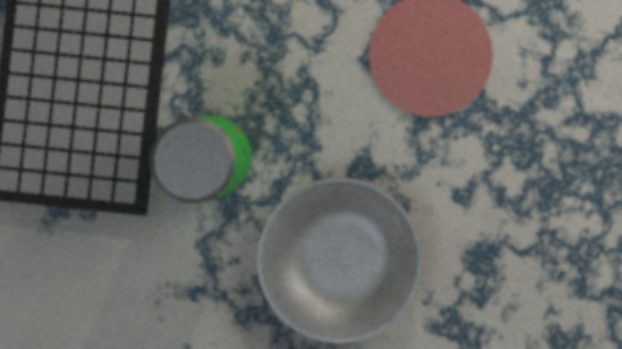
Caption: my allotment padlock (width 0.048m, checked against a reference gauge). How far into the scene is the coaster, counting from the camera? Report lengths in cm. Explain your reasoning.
Real size: about 9.9 cm
Edge pixels: (376, 82), (485, 27)
Apparent size = sqrt((485 - 376)^2 + (82 - 27)^2) = 122 px
Focal length: about 2820 px
Distance = focal length * real size / apparent size = 2820 * 9.9 / 122 = 228.8 cm
